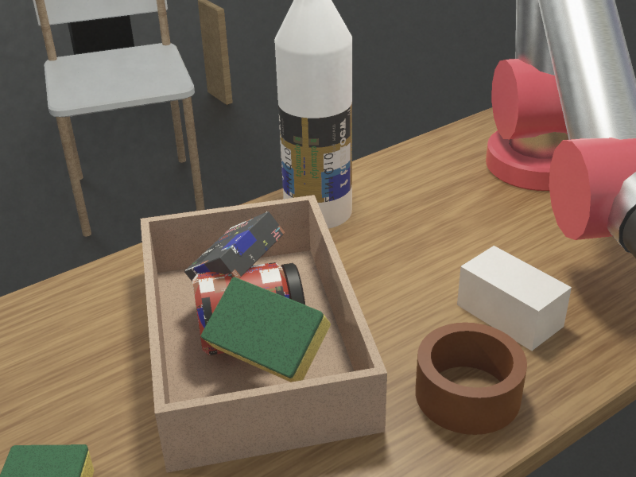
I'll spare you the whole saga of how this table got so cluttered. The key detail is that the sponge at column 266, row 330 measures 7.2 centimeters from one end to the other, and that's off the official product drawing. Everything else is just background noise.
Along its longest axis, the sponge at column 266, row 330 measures 7.2 centimeters.
